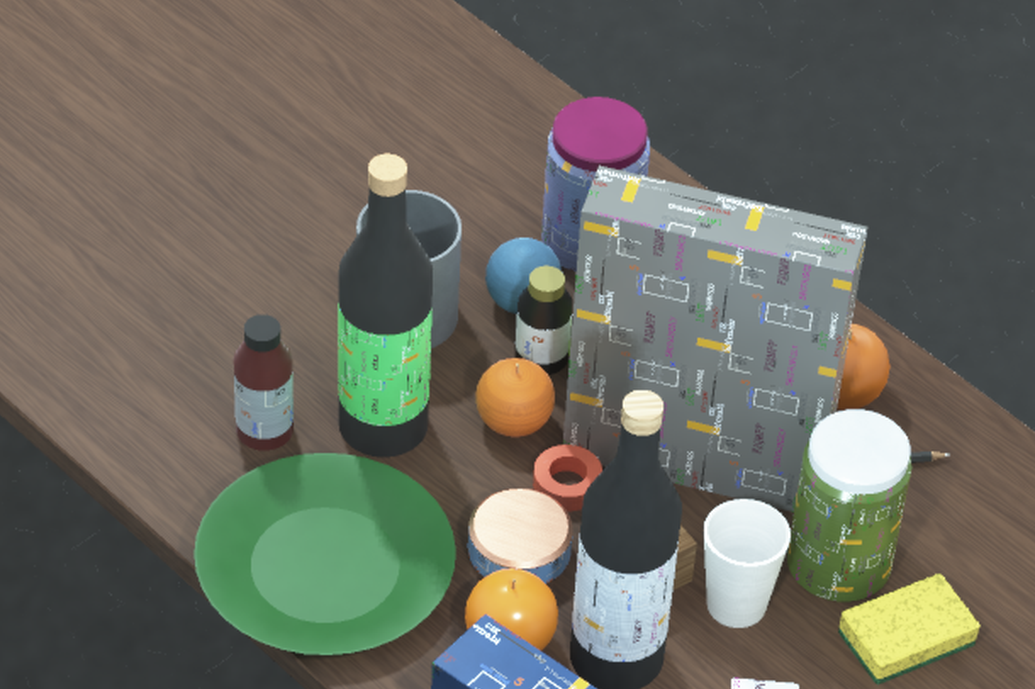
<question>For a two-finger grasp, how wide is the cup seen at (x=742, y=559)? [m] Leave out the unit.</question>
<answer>0.06</answer>
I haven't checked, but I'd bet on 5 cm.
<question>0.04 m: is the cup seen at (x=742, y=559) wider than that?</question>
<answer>yep</answer>
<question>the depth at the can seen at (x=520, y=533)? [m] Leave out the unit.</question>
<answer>2.77</answer>
